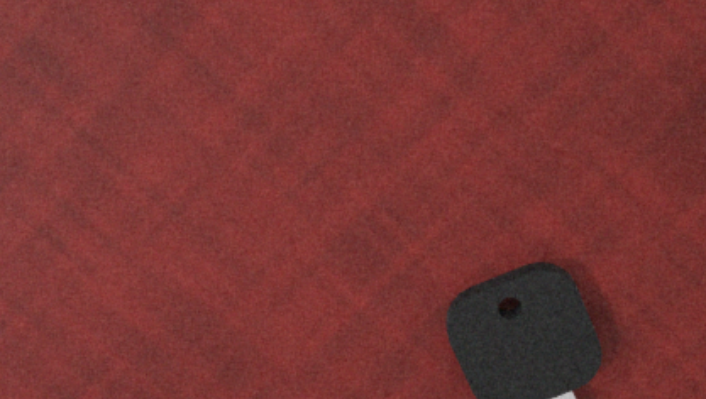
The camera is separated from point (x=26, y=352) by 20 centimetres.
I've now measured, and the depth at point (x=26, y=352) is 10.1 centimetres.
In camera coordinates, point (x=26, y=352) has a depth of 10.1 centimetres.
